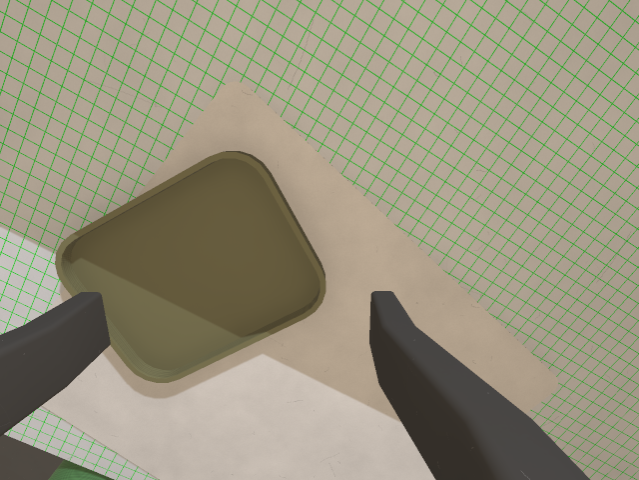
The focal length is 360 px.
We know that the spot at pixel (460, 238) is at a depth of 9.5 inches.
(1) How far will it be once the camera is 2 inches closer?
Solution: It works out to 7.5 inches.
